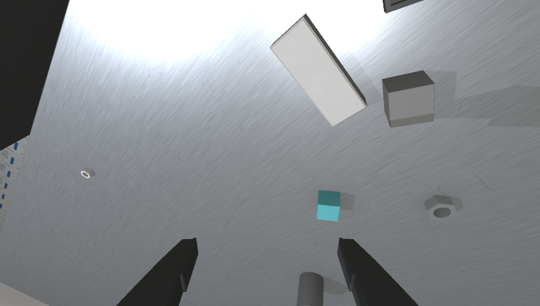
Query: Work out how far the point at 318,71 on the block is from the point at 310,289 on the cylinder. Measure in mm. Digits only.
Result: 334
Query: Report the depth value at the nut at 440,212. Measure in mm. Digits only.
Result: 284
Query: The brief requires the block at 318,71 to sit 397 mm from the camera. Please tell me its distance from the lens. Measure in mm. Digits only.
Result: 205
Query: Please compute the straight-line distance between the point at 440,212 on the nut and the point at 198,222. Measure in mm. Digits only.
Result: 323
